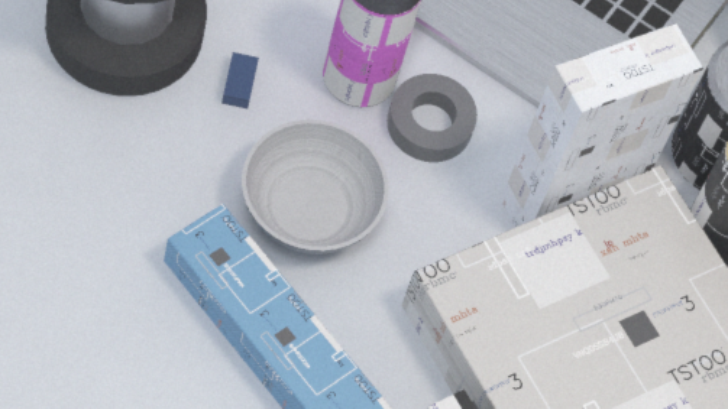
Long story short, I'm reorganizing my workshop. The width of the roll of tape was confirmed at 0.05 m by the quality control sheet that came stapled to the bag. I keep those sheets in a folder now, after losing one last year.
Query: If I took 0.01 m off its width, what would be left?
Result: Going by the figure you gave, it's 0.04 m.
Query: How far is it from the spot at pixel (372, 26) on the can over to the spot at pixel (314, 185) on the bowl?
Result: 0.11 m
